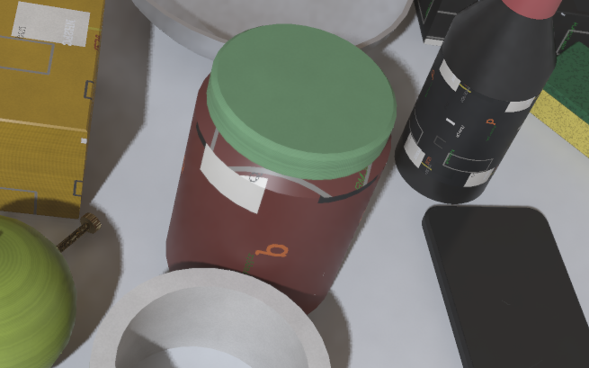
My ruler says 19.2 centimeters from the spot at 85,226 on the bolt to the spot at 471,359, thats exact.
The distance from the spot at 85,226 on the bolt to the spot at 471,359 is 19.2 centimeters.
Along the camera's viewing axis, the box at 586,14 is 61.5 centimeters out.
